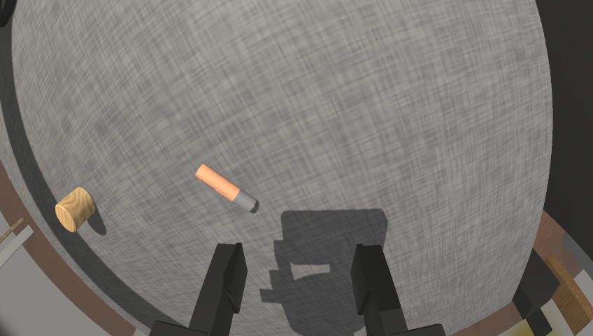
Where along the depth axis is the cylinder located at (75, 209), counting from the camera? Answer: 148mm
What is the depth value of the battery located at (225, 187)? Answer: 149mm
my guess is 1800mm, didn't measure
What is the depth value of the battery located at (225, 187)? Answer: 149mm
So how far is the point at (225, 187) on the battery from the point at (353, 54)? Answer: 113mm
